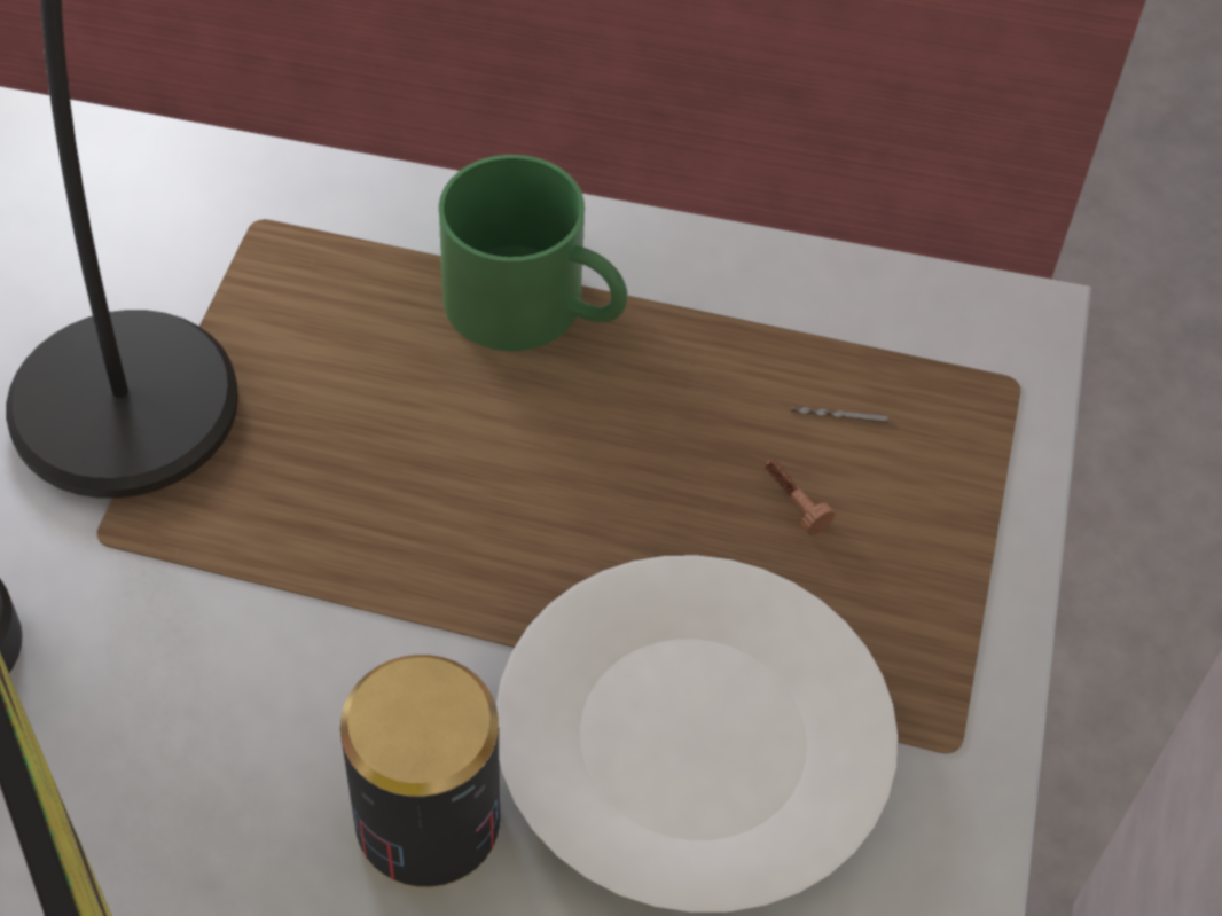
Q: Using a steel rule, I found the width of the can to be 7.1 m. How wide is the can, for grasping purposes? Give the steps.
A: 7.1 m can't be right, so I'll go by the picture.
Distance from the camera ~ 88.1 cm
Endpoints: (346, 770), (499, 770)
Apparent span = 499 - 346 = 153 px
Focal length ~ 1900 px
Actual span = distance from the camera * apparent span / focal length = 88.1 * 153 / 1900 = 7.1 cm
